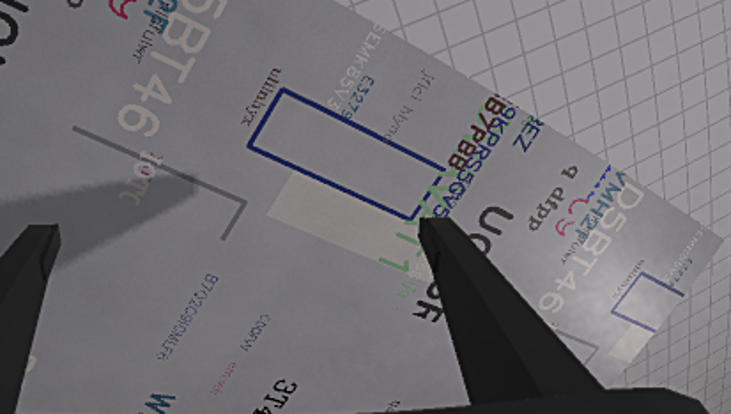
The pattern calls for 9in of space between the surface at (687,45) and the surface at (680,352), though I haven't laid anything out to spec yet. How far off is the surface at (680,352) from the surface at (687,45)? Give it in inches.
Just about 6in.
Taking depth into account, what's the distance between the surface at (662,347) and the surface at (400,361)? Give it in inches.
That's roughly 5in.
